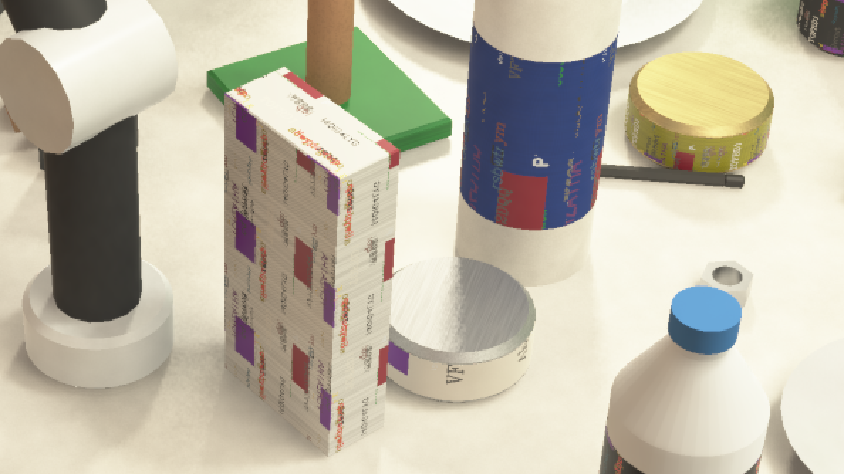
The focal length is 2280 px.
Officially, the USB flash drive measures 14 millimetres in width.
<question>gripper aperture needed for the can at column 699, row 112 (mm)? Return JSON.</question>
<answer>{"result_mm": 83}</answer>
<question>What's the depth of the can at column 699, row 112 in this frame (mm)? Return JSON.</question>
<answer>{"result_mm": 1329}</answer>
